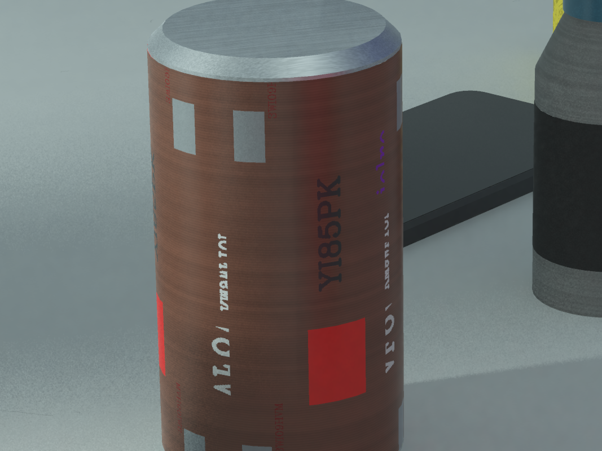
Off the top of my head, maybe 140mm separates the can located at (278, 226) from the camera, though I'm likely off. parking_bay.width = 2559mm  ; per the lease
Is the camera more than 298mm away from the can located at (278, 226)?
yes
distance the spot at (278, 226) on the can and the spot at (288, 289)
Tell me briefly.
About 17mm.
